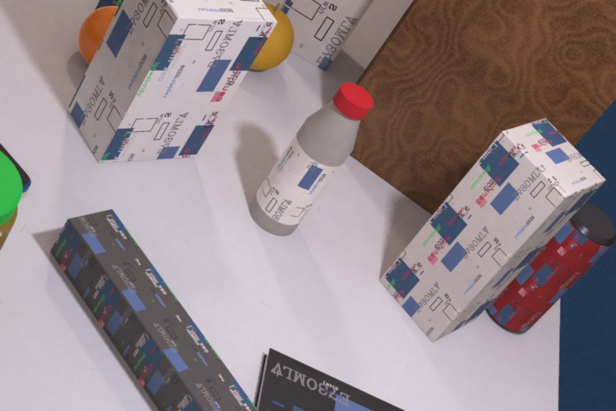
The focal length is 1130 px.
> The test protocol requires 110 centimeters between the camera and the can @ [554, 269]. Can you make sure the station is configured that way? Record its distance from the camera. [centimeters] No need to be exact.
99
